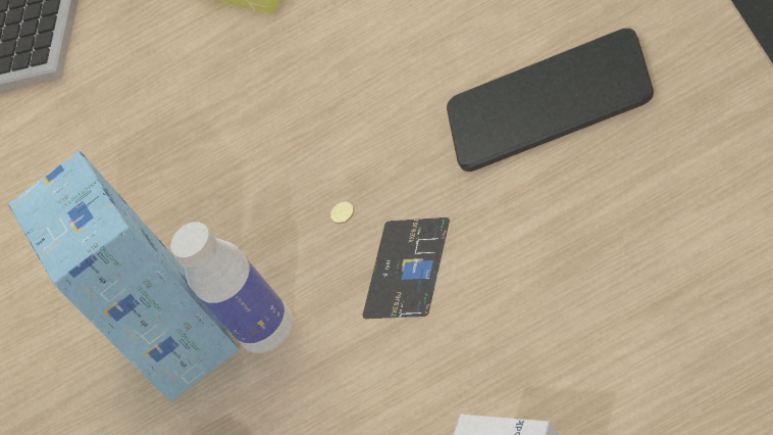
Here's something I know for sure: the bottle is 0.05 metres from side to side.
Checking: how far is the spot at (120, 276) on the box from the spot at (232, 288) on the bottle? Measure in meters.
0.09 metres.
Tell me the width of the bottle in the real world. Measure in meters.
0.05 metres.
